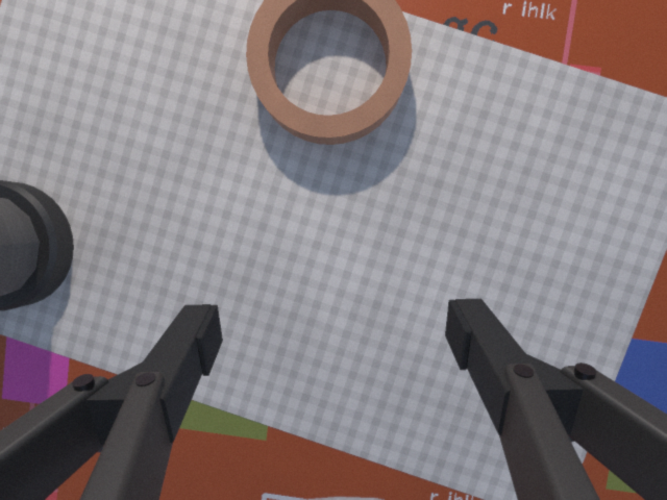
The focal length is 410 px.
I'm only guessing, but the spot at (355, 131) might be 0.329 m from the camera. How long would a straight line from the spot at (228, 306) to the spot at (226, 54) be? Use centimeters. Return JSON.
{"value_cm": 17.5}
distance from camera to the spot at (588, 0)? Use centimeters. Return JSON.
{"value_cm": 27.3}
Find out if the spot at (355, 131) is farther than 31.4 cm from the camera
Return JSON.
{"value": false}
